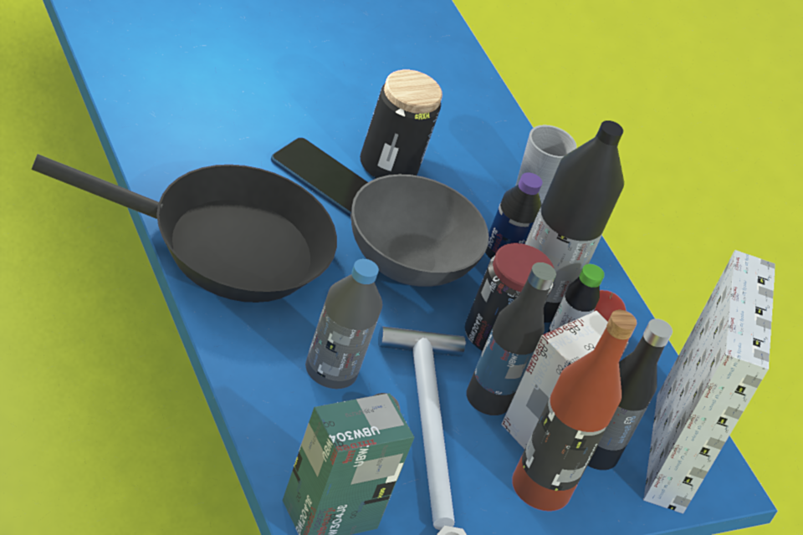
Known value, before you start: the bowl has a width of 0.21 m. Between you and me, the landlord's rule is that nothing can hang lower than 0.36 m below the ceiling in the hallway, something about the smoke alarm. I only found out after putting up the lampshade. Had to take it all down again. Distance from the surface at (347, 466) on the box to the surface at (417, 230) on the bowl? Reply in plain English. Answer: The straight-line distance between the surface at (417, 230) on the bowl and the surface at (347, 466) on the box is 0.66 m.
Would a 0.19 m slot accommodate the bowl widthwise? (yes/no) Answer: No.
